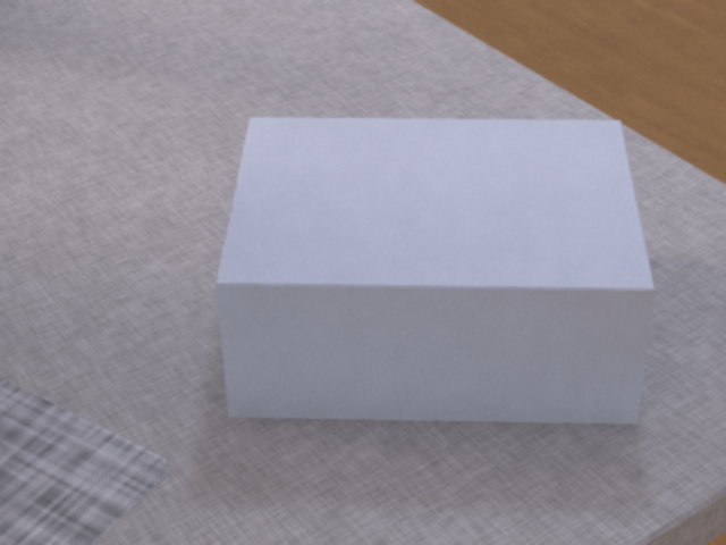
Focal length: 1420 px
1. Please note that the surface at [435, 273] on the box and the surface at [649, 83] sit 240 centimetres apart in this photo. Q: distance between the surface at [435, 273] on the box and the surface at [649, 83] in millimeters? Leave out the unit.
2400
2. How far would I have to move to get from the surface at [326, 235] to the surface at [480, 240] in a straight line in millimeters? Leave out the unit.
77
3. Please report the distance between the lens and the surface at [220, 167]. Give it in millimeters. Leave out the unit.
919
